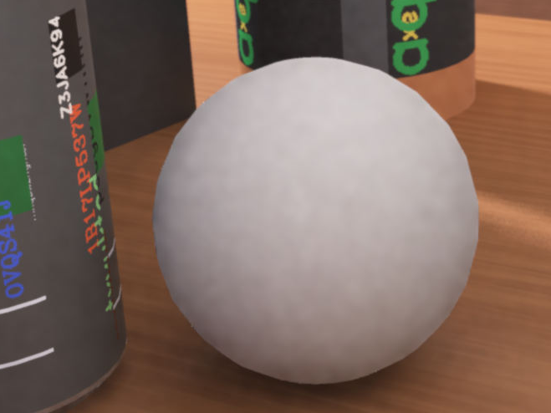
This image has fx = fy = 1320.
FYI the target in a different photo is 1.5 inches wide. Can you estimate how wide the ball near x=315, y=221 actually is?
I'd say 2.1 inches.
